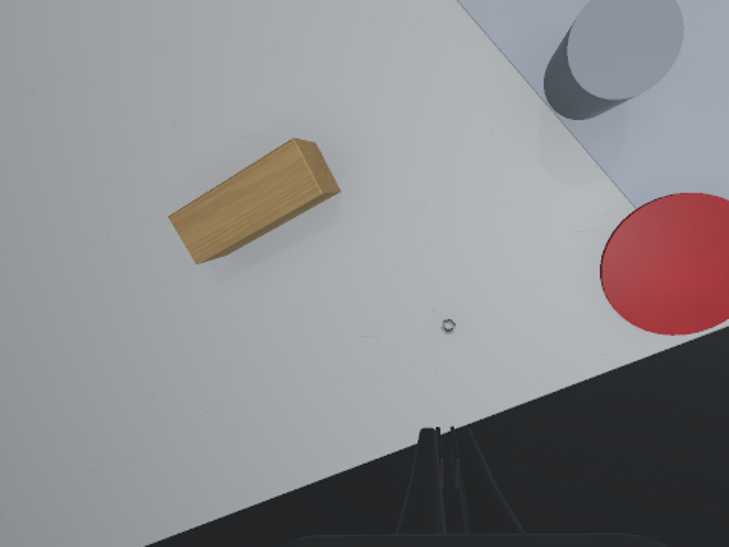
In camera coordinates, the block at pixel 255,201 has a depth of 26 centimeters.
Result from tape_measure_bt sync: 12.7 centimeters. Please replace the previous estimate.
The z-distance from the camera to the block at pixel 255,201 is 12.7 centimeters.
